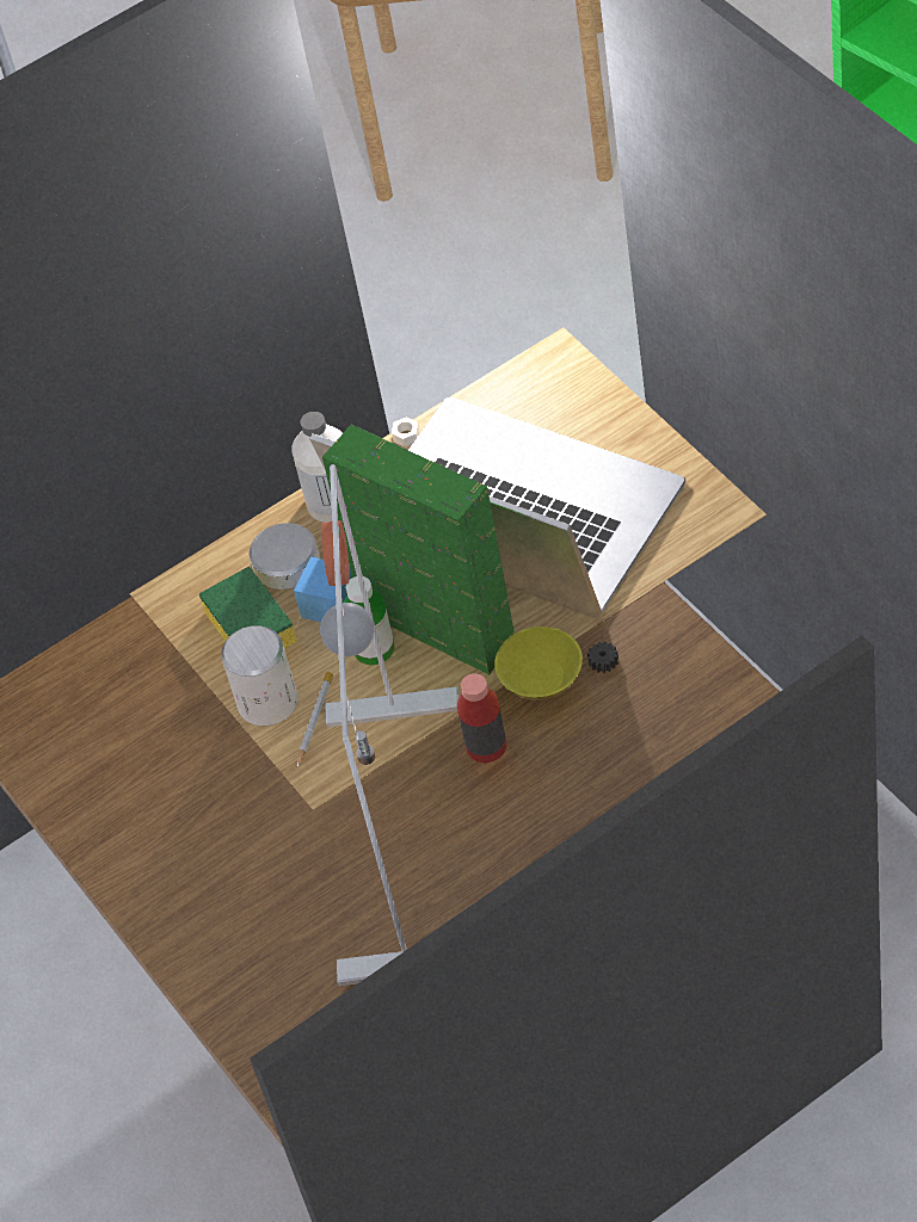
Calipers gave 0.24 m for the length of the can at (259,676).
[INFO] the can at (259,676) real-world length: 0.24 m
